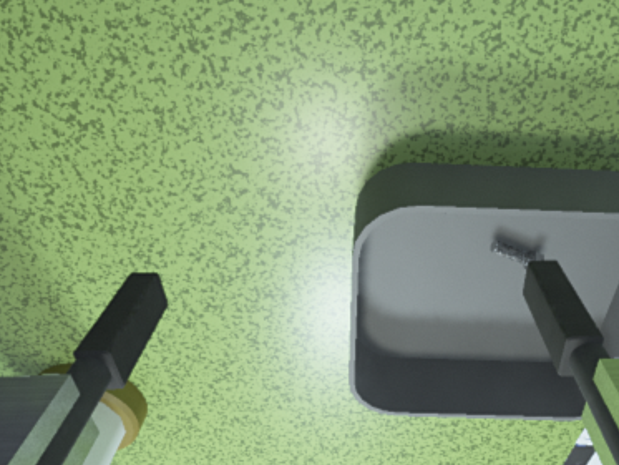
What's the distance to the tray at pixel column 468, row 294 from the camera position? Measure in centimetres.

30.4

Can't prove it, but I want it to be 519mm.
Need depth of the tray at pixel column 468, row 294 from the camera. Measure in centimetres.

30.4

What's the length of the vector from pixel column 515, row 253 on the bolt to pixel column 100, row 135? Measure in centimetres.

25.2

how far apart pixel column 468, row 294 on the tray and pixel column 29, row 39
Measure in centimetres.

29.1

